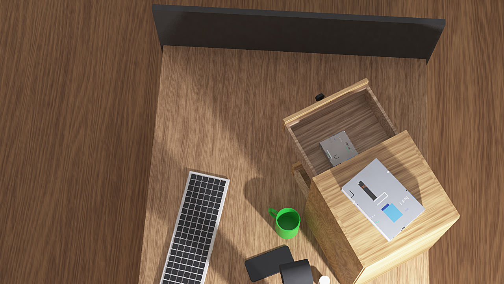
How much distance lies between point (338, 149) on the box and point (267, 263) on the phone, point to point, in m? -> 0.46 m
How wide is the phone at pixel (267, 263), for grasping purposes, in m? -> 0.07 m
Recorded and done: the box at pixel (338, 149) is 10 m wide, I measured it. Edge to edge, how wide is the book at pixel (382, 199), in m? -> 0.13 m
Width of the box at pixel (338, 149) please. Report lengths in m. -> That 10 m doesn't fit this picture. I'd estimate 0.08 m.
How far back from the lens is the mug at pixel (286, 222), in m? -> 2.53 m
